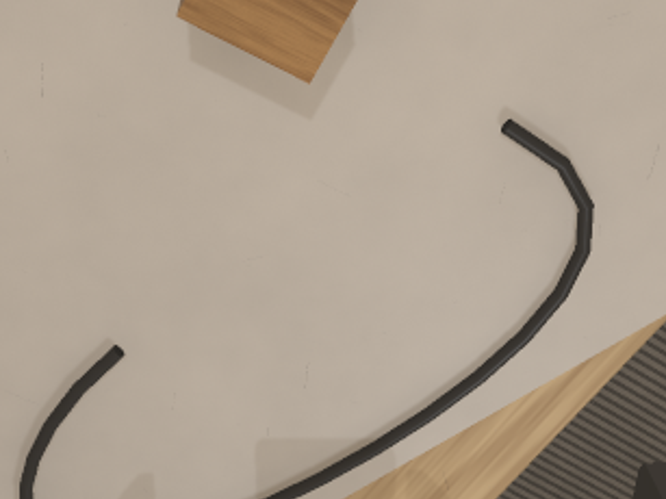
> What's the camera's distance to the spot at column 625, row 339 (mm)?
492 mm
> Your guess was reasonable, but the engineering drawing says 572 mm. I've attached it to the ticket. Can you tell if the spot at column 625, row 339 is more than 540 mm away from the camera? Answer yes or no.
Yes
